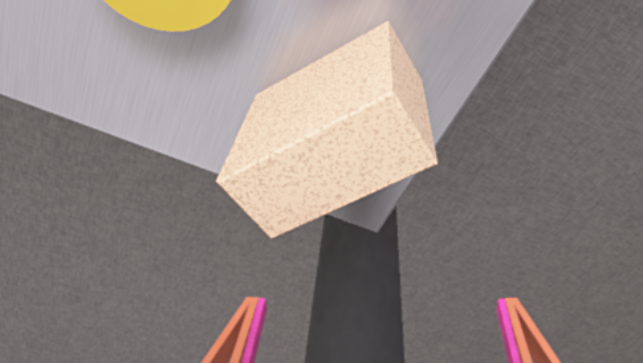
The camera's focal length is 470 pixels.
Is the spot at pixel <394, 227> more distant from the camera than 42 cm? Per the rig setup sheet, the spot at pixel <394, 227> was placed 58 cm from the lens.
yes
